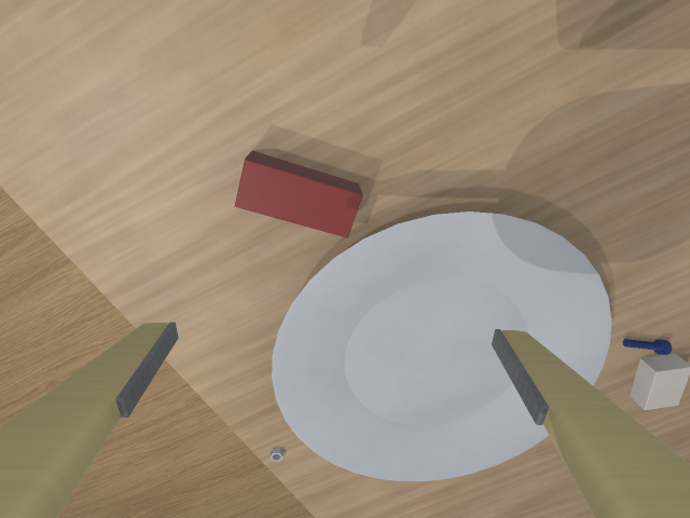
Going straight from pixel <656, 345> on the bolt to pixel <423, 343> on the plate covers 6.9 inches.
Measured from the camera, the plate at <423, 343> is 10.7 inches away.
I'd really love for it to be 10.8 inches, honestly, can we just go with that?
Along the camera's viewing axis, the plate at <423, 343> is 10.7 inches out.
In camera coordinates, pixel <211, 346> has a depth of 10.4 inches.
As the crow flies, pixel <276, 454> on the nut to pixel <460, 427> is 6.1 inches.
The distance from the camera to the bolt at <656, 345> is 11.1 inches.
